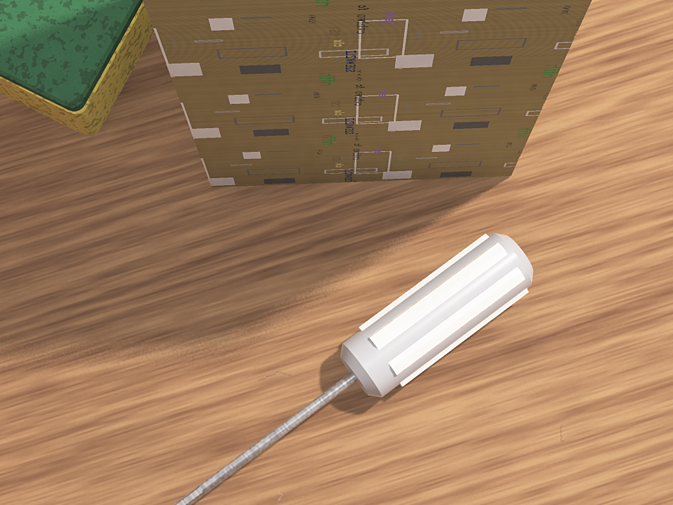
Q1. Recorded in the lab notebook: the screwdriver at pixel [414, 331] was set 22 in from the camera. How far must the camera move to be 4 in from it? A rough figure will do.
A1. It works out to 18 in.

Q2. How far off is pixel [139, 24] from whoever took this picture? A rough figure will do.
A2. It's 23 in away.

